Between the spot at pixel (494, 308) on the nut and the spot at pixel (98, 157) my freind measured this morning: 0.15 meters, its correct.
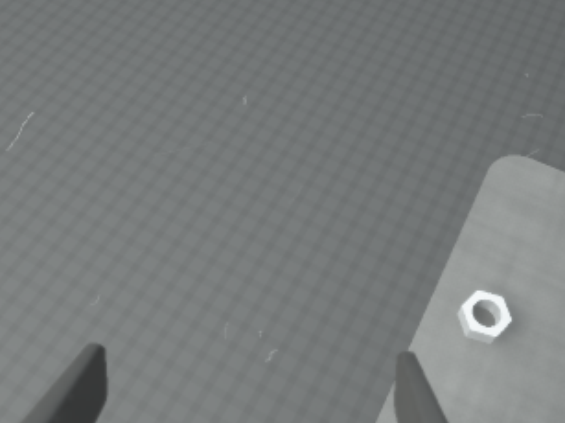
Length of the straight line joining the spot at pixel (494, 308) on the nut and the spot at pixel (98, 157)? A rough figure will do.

0.15 meters

